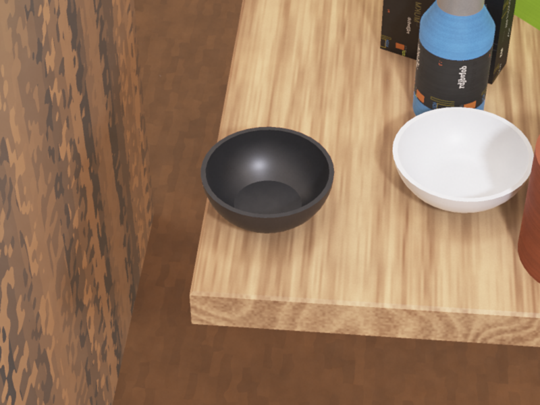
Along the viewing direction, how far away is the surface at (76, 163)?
about 126.3 cm

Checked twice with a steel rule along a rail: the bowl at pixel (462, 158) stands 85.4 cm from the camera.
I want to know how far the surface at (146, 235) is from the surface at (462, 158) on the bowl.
about 90.2 cm

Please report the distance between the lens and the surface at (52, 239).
about 118.2 cm

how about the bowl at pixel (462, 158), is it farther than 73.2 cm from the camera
yes

